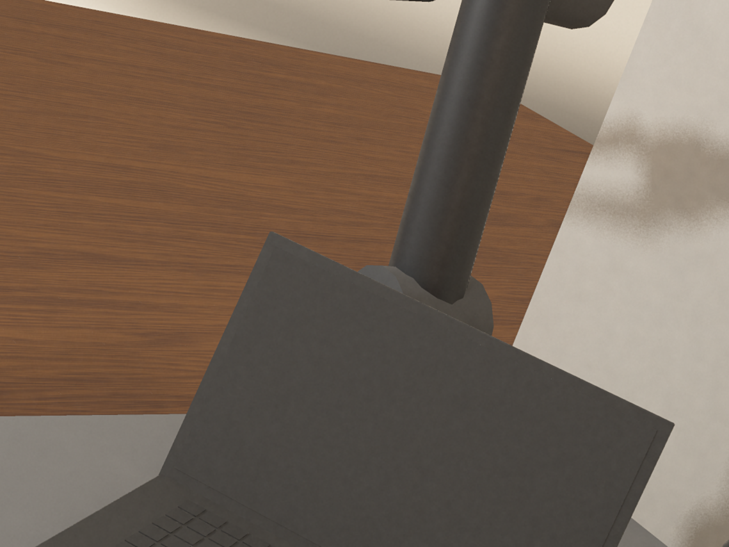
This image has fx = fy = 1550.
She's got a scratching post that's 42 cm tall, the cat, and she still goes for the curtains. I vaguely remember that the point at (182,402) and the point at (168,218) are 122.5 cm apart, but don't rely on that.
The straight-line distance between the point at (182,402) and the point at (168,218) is 103.6 cm.
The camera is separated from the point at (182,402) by 289.7 cm.
